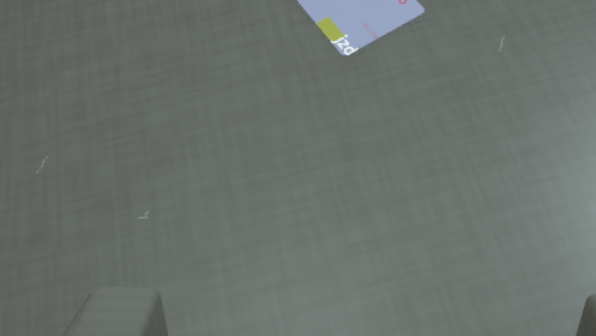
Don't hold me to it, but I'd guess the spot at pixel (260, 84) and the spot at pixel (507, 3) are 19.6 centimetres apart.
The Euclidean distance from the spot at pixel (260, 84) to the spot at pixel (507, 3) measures 14.2 centimetres.
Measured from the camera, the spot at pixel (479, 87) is 29.7 centimetres away.
